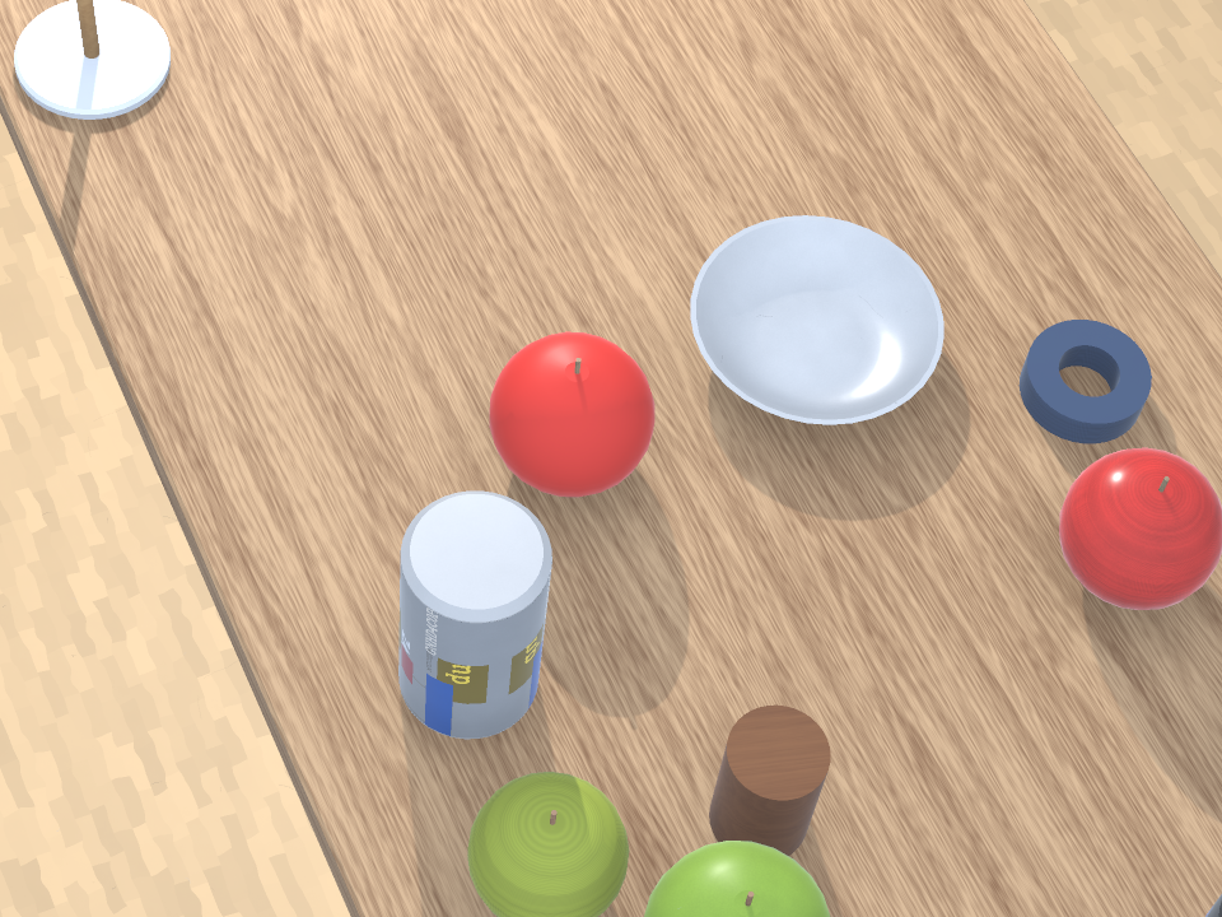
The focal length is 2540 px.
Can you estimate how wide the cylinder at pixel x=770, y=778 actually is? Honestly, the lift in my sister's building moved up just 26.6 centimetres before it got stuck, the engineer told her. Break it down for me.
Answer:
Distance from the camera: about 111.1 cm
Edge pixels: (720, 765), (820, 791)
Apparent size = sqrt((820 - 720)^2 + (791 - 765)^2) = 103 px
Real size = distance from the camera * apparent size / focal length = 111.1 * 103 / 2540 = 4.5 cm
